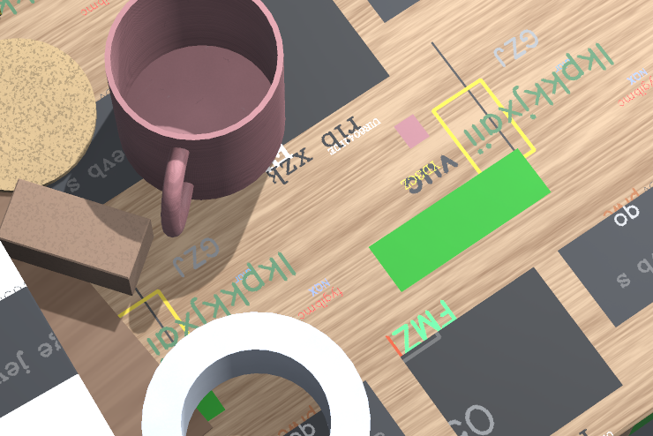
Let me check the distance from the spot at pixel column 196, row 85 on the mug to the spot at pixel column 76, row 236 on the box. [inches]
About 4.6 inches.
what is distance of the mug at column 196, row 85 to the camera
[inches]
About 54.4 inches.
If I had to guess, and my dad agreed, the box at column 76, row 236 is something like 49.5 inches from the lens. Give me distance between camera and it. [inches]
About 52.1 inches.
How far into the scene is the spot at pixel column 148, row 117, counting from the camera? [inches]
About 54.2 inches.
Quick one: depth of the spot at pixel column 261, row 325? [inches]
About 50.9 inches.
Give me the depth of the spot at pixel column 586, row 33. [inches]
About 55 inches.
